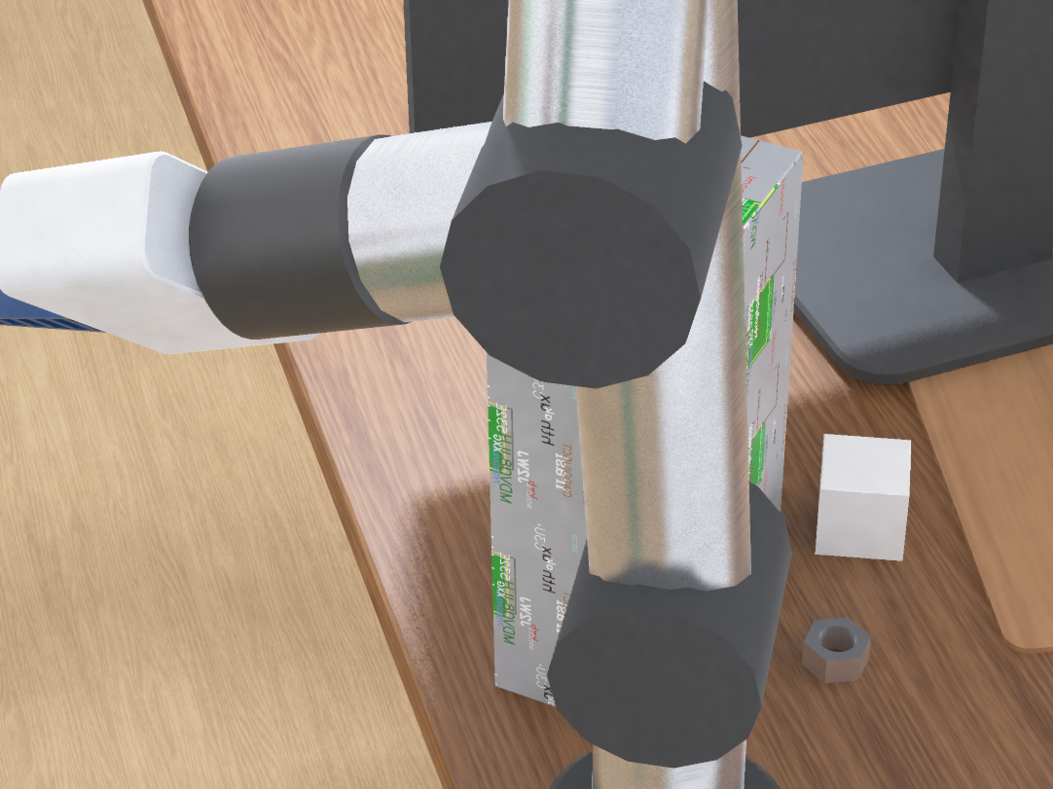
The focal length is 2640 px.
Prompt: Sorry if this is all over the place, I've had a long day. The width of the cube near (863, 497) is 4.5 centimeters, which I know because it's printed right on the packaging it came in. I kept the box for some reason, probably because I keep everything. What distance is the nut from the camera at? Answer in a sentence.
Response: The camera sees the nut at a depth of 130.4 centimeters.

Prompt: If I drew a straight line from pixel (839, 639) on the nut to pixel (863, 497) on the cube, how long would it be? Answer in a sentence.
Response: The 3D distance between pixel (839, 639) on the nut and pixel (863, 497) on the cube comes to 7.8 centimeters.

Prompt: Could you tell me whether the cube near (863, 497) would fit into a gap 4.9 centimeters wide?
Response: Yes

